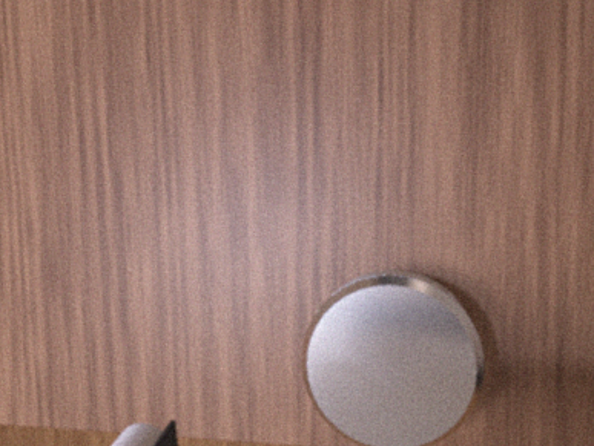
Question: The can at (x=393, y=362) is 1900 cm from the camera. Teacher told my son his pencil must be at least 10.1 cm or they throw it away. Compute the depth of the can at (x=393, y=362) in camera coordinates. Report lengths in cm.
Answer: Roughly 18.2 cm. The 1900 cm figure must have the wrong number or unit.

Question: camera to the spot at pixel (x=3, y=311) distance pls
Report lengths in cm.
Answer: 28.2 cm

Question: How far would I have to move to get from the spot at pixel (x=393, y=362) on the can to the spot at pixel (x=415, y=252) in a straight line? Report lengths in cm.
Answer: 6 cm

